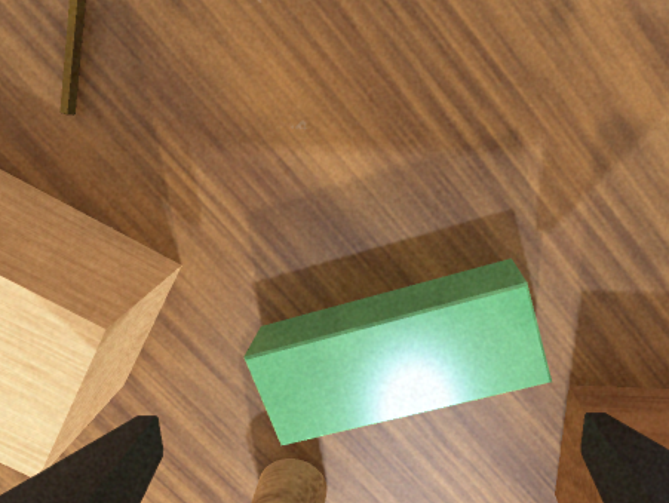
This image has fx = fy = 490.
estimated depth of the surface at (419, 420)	16.3 centimetres
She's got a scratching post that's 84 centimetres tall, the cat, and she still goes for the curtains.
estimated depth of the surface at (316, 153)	13.8 centimetres
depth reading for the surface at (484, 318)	12.7 centimetres
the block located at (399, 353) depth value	13.4 centimetres
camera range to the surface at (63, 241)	13.7 centimetres
